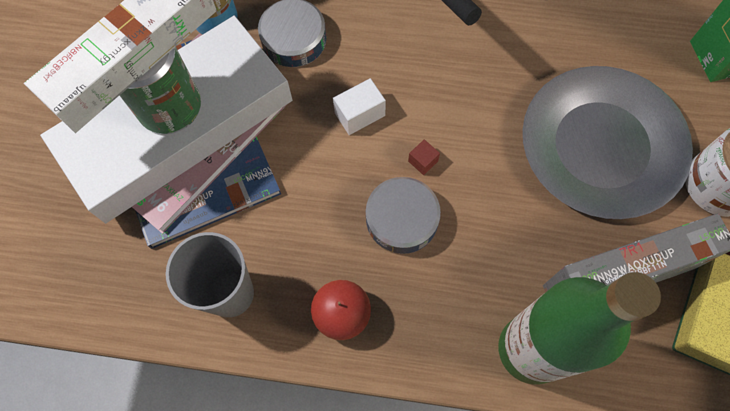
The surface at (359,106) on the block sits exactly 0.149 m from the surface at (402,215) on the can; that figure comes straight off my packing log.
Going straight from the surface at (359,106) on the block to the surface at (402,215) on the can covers 0.149 m.
